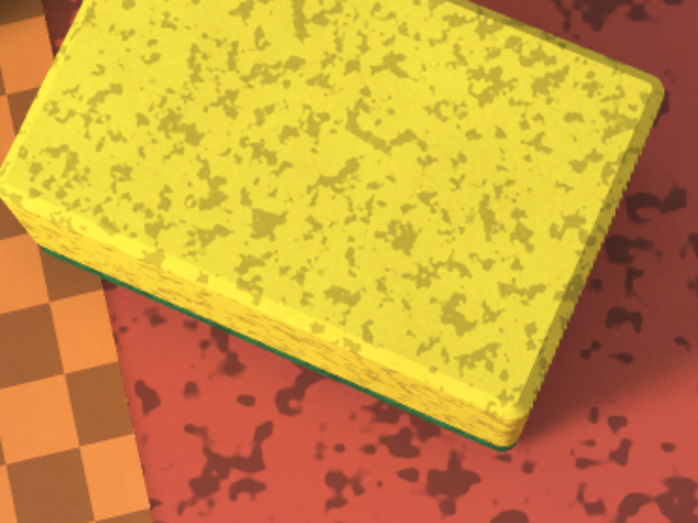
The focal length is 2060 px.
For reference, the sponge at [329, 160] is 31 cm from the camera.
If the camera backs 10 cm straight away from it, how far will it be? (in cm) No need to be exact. 41 cm
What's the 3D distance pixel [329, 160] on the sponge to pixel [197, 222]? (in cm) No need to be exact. 2 cm
